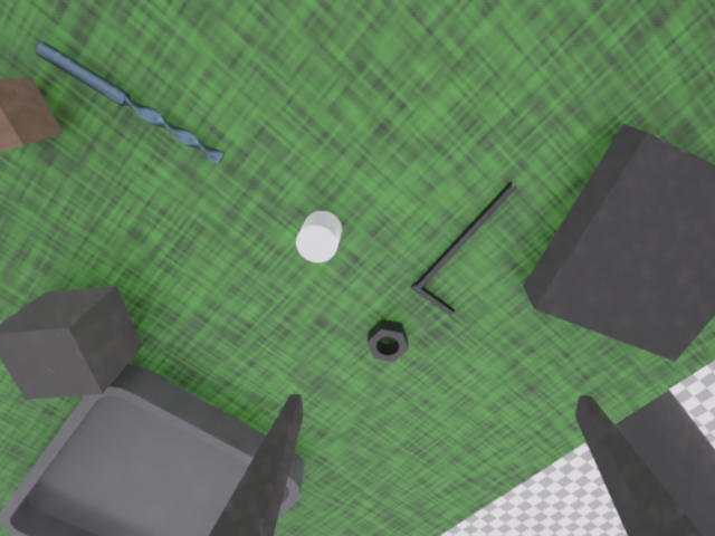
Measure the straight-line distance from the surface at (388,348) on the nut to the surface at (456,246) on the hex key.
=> 3 inches
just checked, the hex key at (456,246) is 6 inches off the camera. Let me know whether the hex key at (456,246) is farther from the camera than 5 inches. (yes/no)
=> Yes
